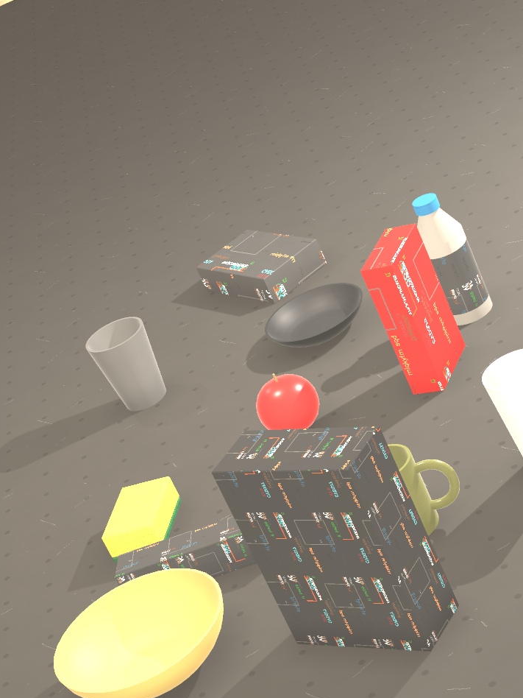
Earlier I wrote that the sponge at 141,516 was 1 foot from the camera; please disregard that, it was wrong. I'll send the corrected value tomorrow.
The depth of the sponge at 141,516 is 7 feet.
